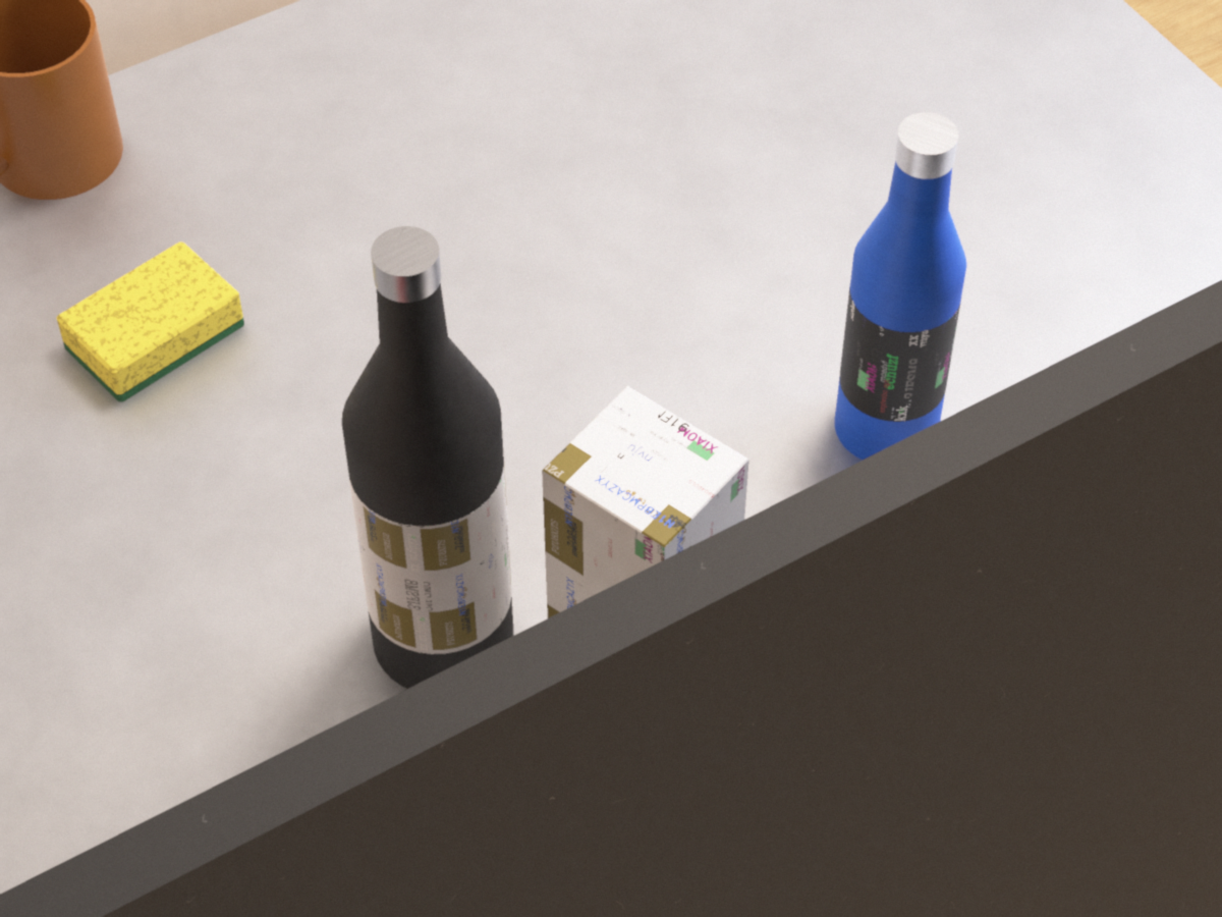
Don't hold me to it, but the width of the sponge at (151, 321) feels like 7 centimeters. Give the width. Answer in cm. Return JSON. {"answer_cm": 6.5}
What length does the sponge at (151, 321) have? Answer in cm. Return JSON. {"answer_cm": 9.6}
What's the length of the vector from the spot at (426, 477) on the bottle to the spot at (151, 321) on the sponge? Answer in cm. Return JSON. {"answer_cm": 33.7}
